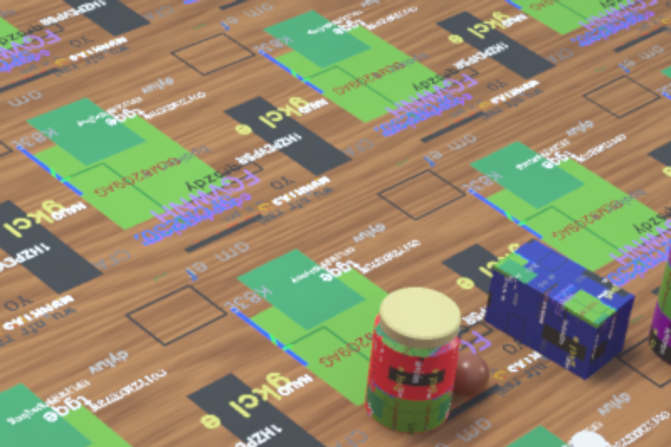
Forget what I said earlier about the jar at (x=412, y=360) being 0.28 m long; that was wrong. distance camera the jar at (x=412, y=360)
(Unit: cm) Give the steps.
Real size ≈ 13.6 cm
Endpoints: (400, 432), (424, 290)
Apparent size = √((424 − 400)² + (432 − 290)²) = 144 px
Focal length ≈ 1920 px
Depth = focal length × real size / apparent size = 1920 × 13.6 / 144 = 181.3 cm
